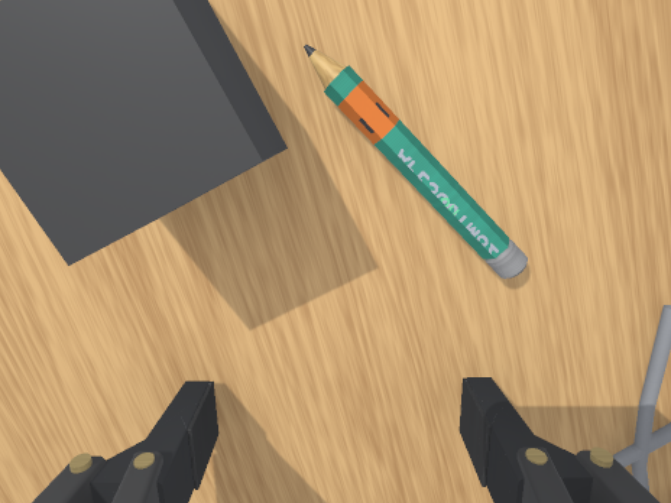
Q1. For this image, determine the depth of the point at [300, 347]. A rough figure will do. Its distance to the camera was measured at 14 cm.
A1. Relative to the camera, the point at [300, 347] sits at a depth of 14 cm.

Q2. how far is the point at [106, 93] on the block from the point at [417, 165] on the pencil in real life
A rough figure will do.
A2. The straight-line distance between the point at [417, 165] on the pencil and the point at [106, 93] on the block is 7 cm.

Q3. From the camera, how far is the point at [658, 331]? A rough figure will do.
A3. The range from the camera to the point at [658, 331] is 14 cm.

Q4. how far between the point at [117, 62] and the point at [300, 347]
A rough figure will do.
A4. Measured point to point, the point at [117, 62] and the point at [300, 347] are 10 cm apart.

